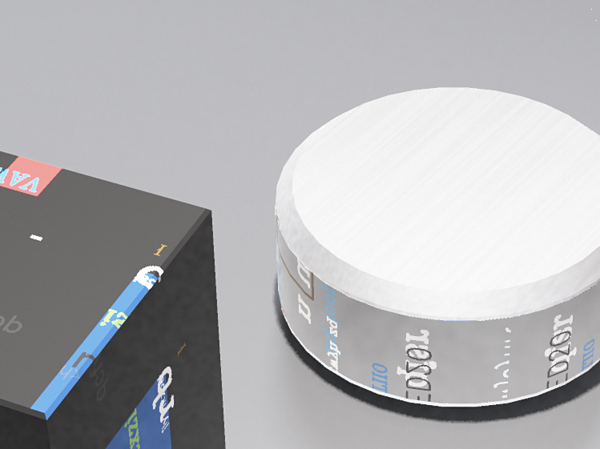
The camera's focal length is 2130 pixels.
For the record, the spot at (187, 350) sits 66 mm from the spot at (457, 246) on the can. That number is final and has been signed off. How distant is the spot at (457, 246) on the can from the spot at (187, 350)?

66 mm

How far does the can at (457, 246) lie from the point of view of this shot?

427 mm

